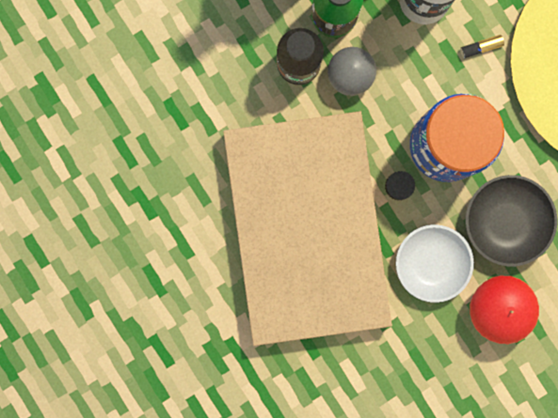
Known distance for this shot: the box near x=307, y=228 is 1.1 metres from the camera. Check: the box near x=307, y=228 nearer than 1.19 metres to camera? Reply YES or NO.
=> YES
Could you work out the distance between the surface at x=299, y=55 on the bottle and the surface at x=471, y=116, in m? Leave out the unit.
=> 0.16
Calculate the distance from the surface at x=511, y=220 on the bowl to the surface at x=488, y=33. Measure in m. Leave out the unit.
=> 0.19
